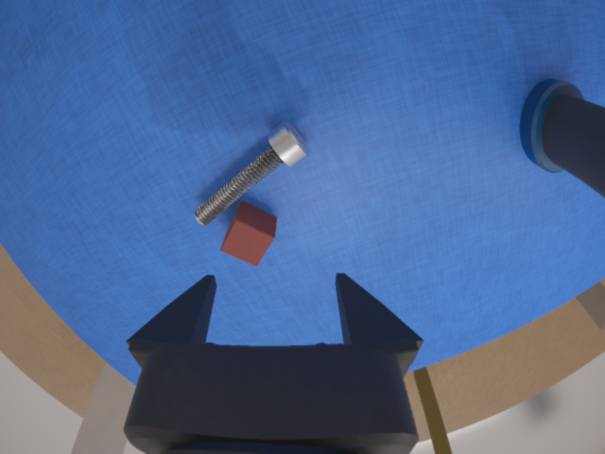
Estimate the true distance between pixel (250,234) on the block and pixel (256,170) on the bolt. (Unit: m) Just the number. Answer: 0.048
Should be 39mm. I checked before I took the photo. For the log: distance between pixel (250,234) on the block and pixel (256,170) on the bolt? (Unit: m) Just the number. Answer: 0.039
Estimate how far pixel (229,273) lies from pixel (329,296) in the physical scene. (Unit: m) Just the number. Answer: 0.086
